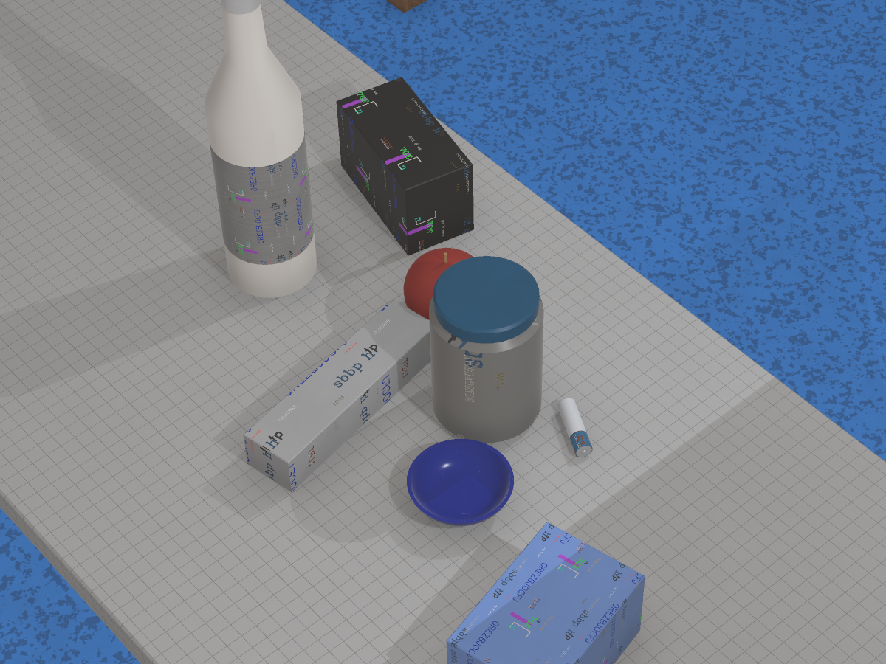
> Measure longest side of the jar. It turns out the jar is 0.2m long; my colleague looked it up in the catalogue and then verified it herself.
0.2m
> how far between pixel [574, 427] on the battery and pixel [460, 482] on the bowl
0.14m
